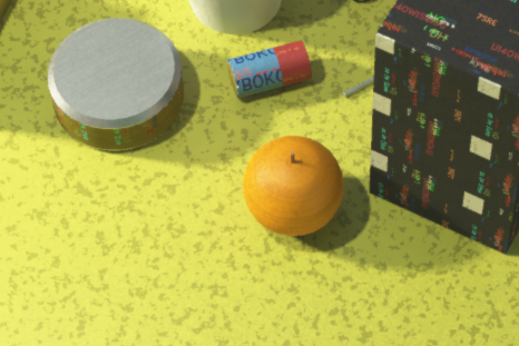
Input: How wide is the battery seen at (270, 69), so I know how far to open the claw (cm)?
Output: Around 2.4 cm across.
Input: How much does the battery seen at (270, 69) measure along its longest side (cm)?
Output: It's about 5.1 cm long.
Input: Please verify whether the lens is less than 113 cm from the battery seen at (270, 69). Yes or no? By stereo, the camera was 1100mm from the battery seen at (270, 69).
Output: Yes
